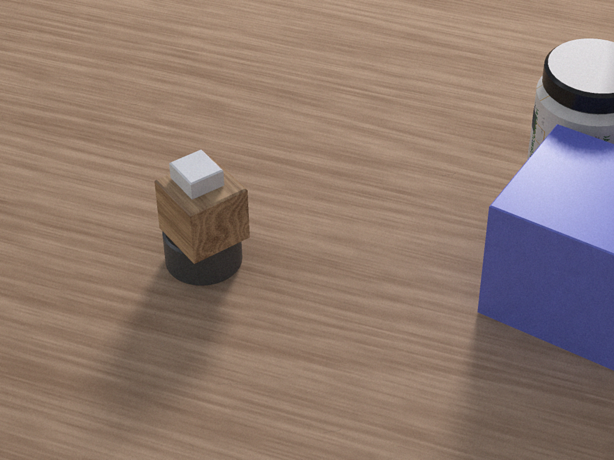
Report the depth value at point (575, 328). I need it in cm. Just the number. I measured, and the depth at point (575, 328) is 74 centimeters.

74

